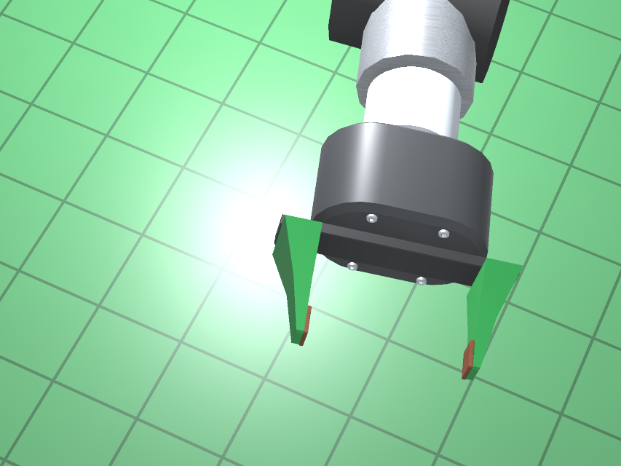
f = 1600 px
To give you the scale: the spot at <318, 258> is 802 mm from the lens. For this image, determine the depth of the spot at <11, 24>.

871 mm

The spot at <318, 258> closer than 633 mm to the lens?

no

